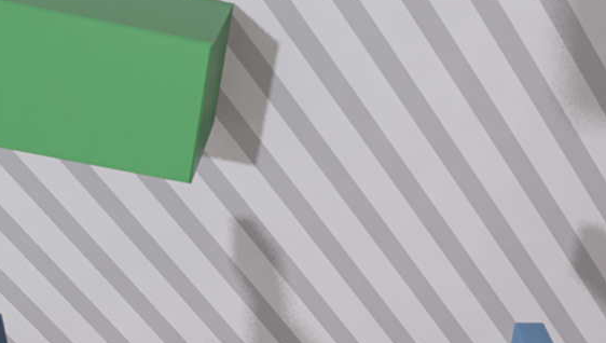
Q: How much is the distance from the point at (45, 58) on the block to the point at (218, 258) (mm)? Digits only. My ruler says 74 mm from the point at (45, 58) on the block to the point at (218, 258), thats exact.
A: 74
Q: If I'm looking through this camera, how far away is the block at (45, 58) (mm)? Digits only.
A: 145
